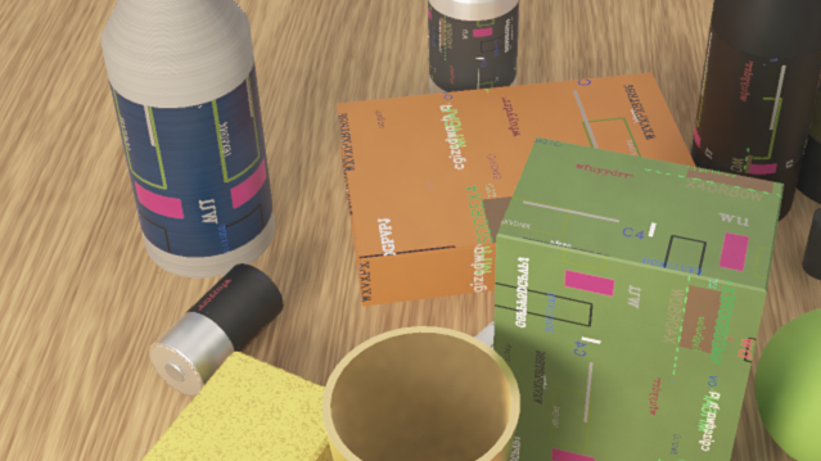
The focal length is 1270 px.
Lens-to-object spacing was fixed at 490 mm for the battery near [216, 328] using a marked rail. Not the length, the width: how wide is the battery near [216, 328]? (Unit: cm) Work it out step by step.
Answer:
Depth = 49.0 cm (given)
Endpoints: (194, 305), (238, 351)
Apparent span = sqrt((238 - 194)^2 + (351 - 305)^2) = 64 px
True span = depth * apparent span / focal length = 49.0 * 64 / 1270 = 2.5 cm
